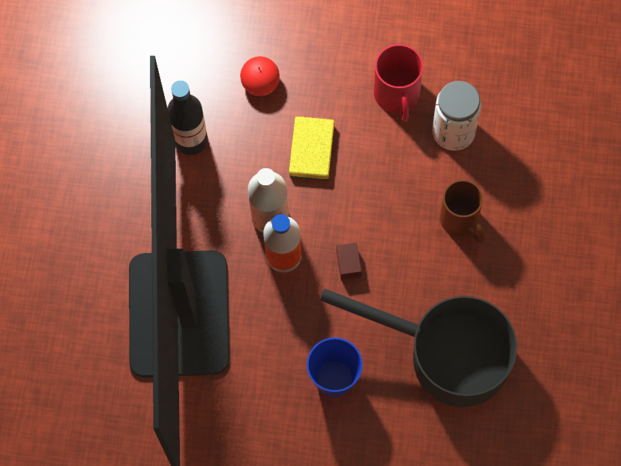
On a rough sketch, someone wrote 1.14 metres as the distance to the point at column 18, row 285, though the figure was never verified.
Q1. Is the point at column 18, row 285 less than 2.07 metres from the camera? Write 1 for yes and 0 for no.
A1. 0

